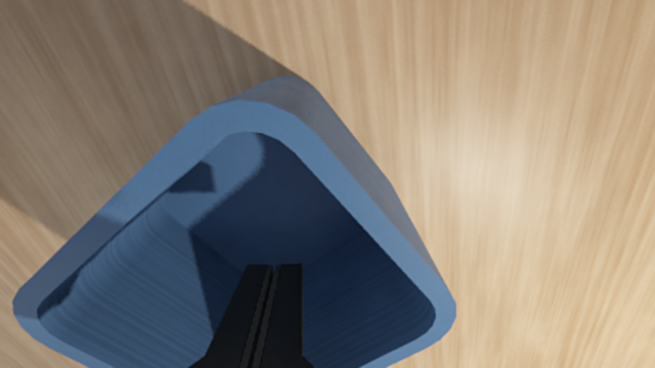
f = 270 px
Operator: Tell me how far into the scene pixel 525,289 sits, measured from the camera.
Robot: Approx. 17.3 cm
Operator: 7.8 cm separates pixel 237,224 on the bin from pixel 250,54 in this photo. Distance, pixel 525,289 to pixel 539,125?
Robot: Approx. 10.3 cm
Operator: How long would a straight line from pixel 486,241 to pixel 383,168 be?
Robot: Approx. 7.4 cm
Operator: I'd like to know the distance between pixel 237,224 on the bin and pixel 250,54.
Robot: 7.8 cm
